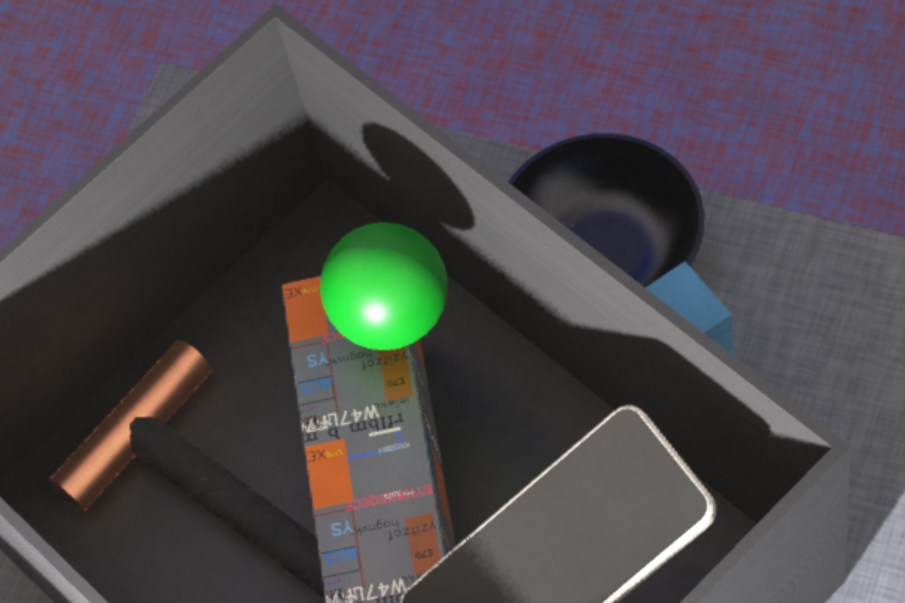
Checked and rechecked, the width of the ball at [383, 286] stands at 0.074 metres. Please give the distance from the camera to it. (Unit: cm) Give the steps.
Physical size: about 7.4 cm (as stated)
Opposite edges: (328, 313), (440, 258)
Size in the image = sqrt((440 - 328)^2 + (313 - 258)^2) = 125 px
Focal length: about 2390 px
Depth = focal length * physical size / size in the image = 2390 * 7.4 / 125 = 141.5 cm
